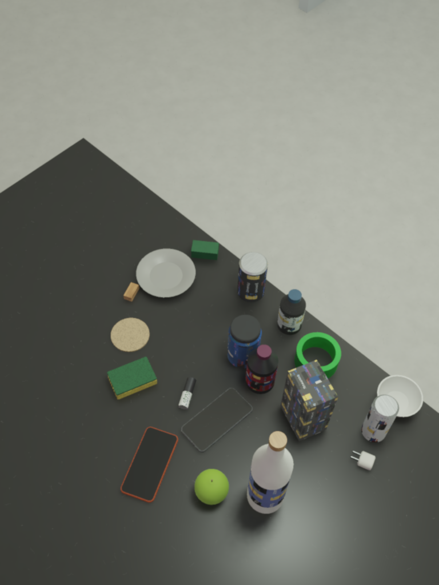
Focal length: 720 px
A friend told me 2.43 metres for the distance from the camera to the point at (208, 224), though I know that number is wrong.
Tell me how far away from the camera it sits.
about 2.84 metres

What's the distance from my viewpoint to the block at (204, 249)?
about 1.78 metres

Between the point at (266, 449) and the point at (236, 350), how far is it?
about 0.33 metres

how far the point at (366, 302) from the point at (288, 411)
about 1.2 metres

